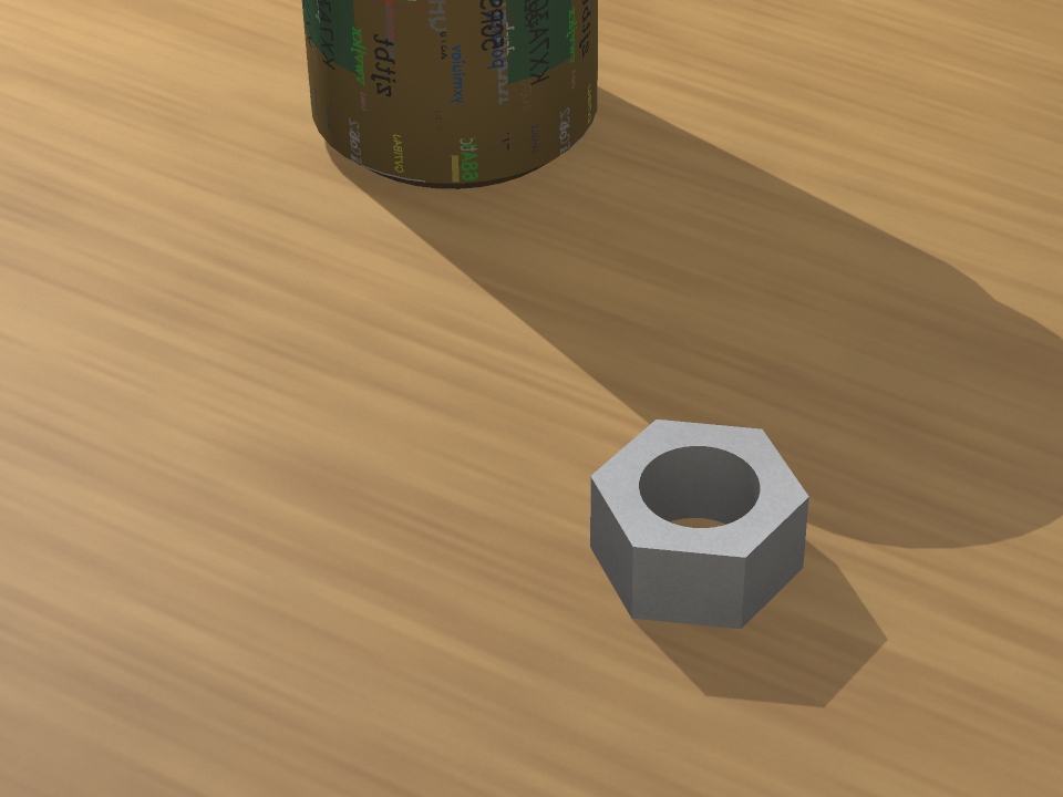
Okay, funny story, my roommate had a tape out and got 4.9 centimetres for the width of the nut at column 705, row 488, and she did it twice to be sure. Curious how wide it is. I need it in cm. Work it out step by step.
True size ≈ 4.9 cm (from the question)
Answer: 4.9 cm
